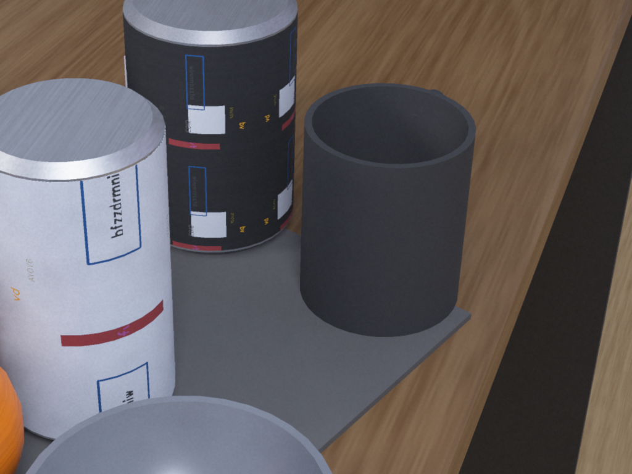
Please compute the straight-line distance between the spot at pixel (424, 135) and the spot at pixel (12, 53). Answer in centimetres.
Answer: 30 centimetres
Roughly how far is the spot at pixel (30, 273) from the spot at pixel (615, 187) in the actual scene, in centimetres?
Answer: 79.3 centimetres
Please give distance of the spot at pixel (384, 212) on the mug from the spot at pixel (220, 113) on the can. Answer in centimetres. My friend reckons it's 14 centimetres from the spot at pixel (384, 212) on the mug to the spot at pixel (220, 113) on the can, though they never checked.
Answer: 8.6 centimetres
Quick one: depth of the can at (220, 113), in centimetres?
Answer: 55.5 centimetres
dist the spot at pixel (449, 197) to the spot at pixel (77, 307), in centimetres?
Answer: 15.7 centimetres
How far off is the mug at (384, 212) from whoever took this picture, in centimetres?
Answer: 51.9 centimetres
